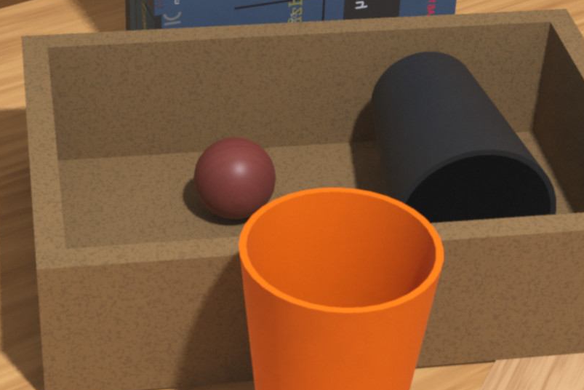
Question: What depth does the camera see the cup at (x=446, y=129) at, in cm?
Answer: Approximately 79.9 cm.

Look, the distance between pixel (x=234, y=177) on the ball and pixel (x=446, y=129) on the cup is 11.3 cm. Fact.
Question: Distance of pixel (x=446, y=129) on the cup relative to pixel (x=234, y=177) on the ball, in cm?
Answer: 11.3 cm.

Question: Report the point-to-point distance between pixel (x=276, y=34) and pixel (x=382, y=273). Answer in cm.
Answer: Approximately 21.2 cm.

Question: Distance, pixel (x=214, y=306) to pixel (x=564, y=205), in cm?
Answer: Approximately 23.9 cm.

